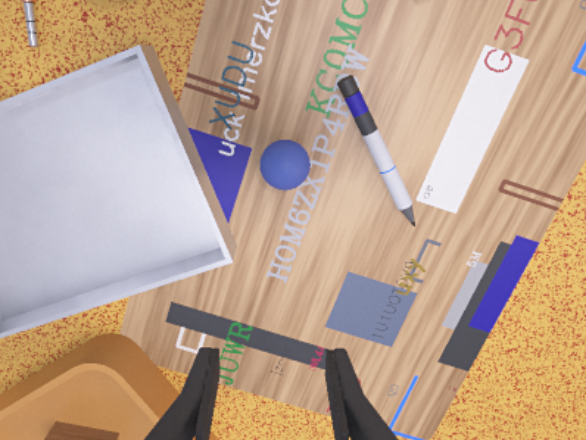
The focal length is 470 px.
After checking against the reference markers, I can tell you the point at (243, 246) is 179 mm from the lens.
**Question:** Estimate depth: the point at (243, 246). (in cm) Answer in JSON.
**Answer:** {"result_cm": 17.9}

